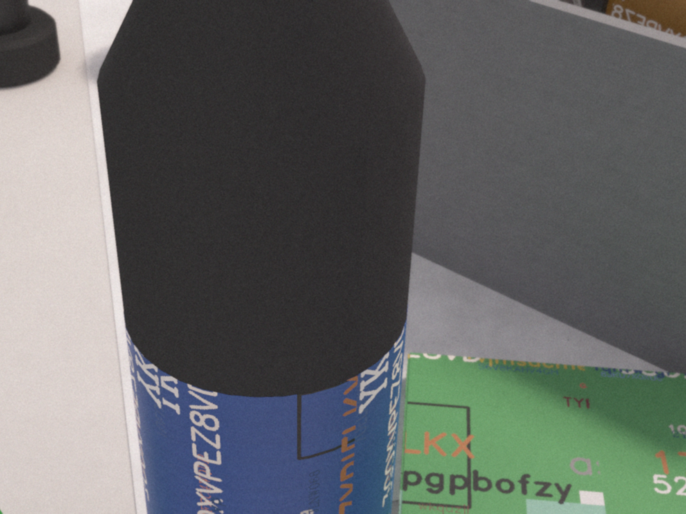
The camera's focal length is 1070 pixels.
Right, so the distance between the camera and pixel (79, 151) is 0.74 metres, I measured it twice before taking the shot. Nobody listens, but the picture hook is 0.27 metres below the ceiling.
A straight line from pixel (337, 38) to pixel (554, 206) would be 0.32 metres long.
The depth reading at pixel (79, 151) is 0.74 metres.
